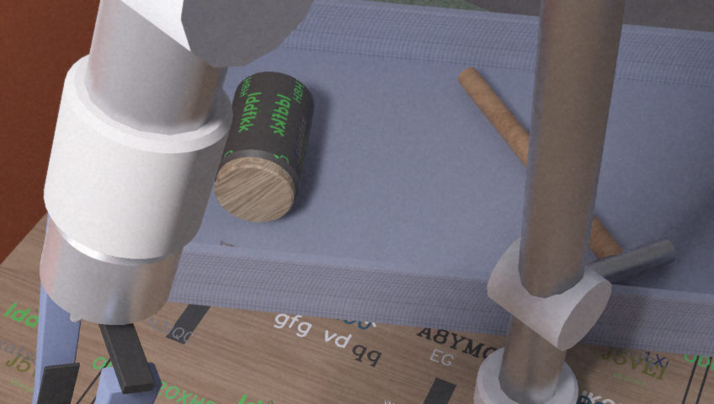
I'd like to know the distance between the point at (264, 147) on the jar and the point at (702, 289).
approx 44.5 centimeters

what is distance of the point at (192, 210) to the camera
49.1 centimeters from the camera.

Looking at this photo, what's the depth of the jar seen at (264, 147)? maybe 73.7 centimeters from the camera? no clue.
Somewhere near 119.9 centimeters.

